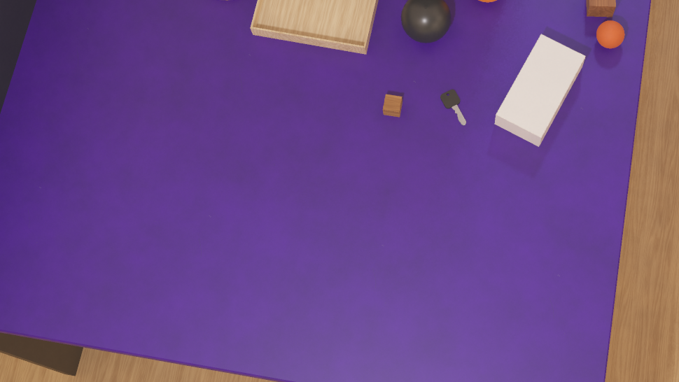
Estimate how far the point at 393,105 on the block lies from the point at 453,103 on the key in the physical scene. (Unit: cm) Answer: about 9 cm
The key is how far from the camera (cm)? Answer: about 162 cm
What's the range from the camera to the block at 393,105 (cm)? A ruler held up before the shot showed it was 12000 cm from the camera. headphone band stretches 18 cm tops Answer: I think there's been a mix-up: it looks like 160 cm, not 12000 cm.
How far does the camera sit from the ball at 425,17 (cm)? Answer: about 159 cm
